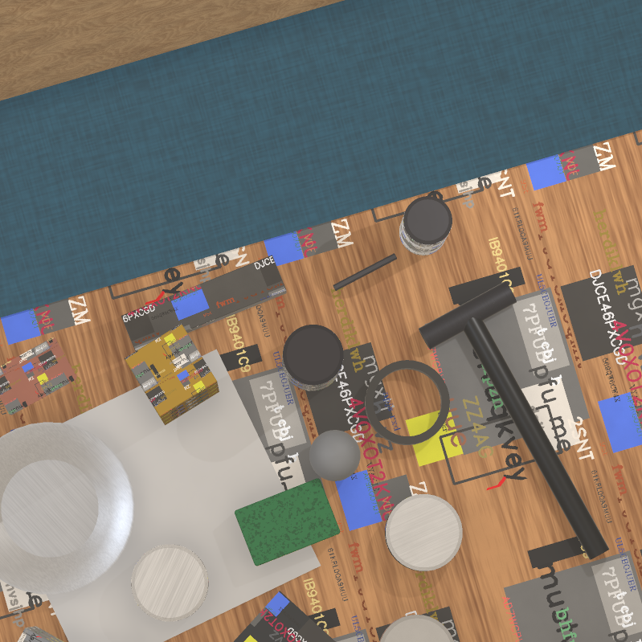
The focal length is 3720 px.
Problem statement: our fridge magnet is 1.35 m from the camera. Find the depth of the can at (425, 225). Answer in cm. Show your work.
Actual size ≈ 5.1 cm
Endpoints: (403, 217), (447, 234)
Size in pixels = √((447 − 403)² + (234 − 217)²) = 47 px
Distance = focal length × actual size / size in pixels = 3720 × 5.1 / 47 = 403.7 cm
